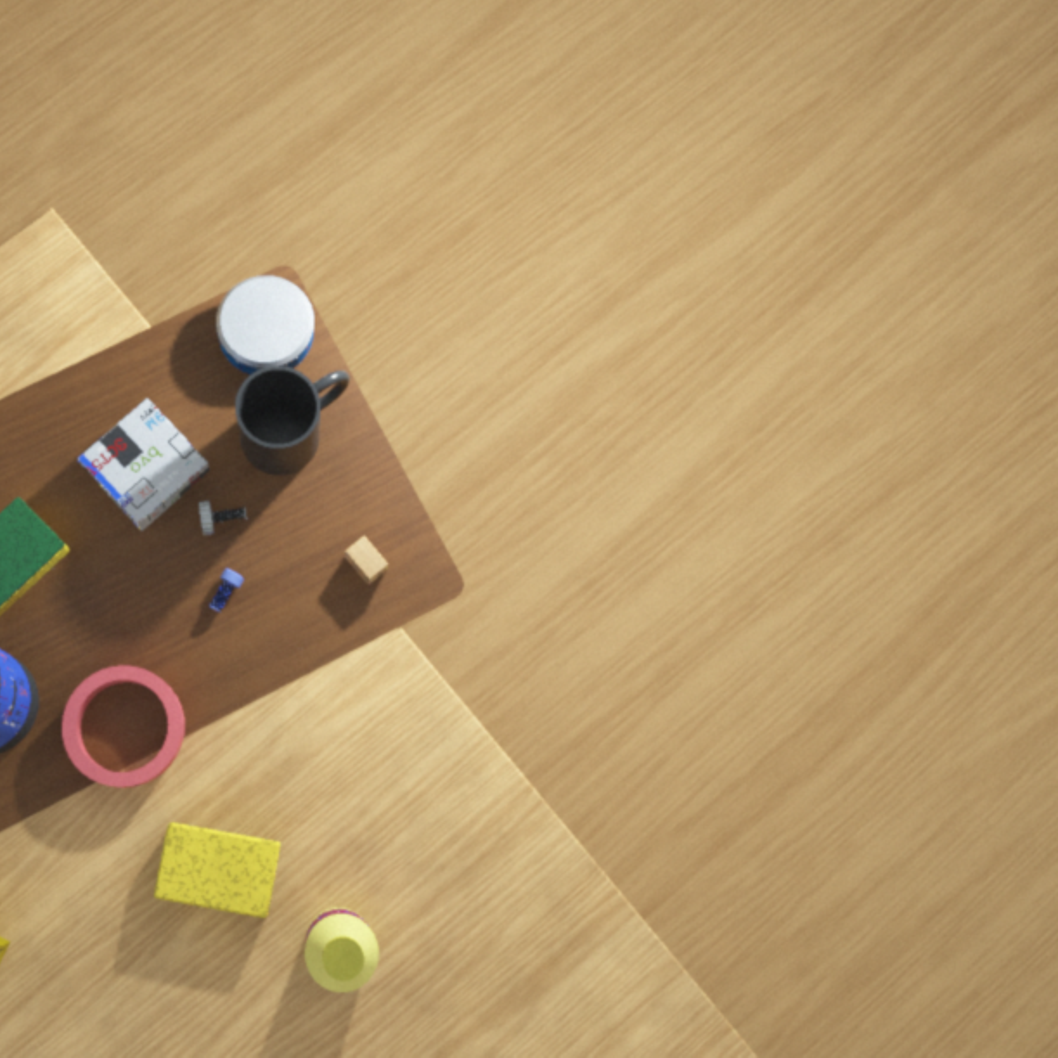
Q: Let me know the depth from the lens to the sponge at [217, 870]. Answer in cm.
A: 114.9 cm
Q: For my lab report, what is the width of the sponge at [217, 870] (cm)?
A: 6.1 cm
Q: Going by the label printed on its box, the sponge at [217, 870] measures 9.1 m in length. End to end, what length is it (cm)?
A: About 9.1 cm, going by the photo. Is 9.1 m a typo?
